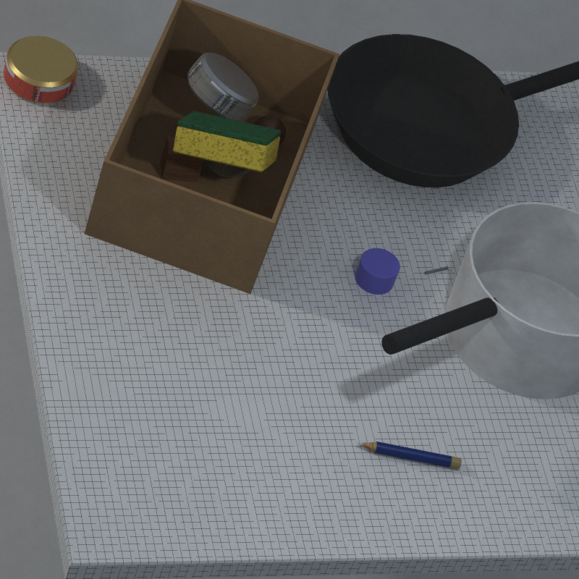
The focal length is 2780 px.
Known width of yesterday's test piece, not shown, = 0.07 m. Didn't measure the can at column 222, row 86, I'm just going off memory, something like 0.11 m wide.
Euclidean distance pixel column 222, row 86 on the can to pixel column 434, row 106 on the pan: 0.34 m.
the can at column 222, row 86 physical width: 0.08 m.
